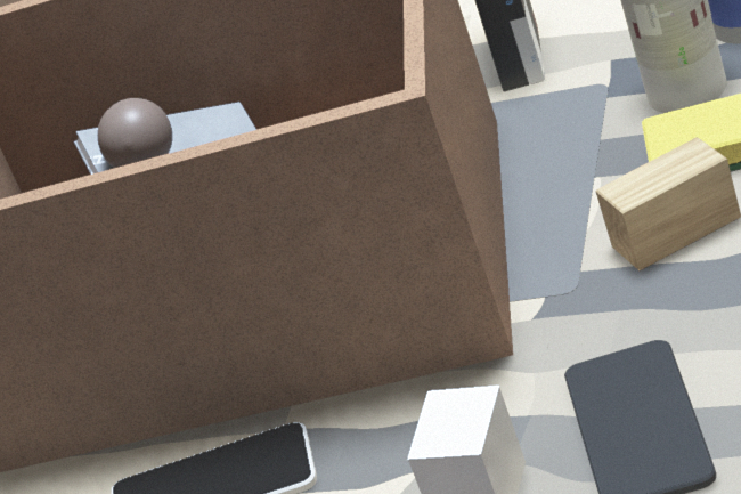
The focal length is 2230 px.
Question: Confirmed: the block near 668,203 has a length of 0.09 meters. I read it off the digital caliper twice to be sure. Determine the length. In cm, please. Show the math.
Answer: True size = 9.0 cm (as stated)
Answer: 9.0 cm
